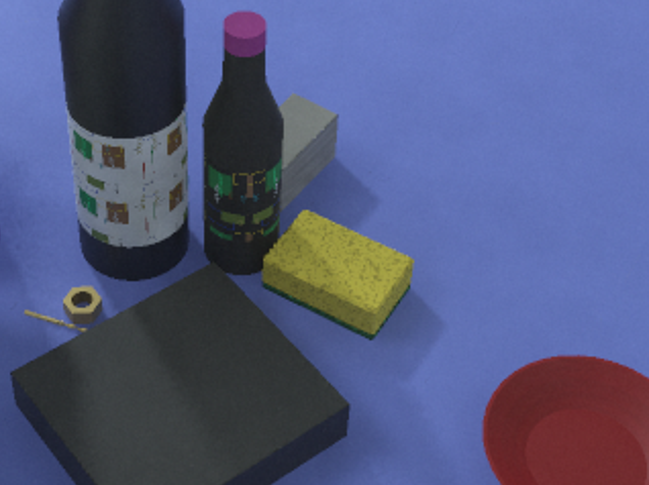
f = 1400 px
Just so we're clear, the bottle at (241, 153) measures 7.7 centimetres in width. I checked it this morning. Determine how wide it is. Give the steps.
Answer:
Actual size ≈ 7.7 cm (given)
Answer: 7.7 cm
